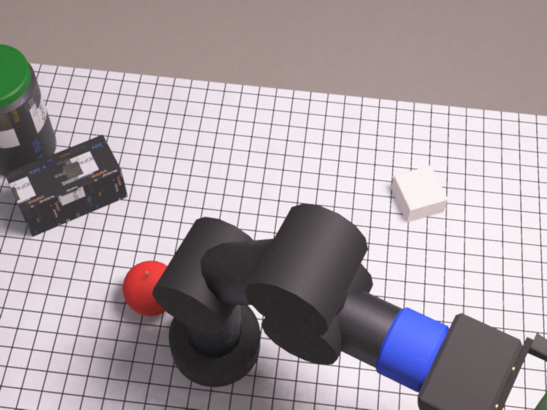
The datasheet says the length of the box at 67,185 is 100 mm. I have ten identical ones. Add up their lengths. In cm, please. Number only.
100
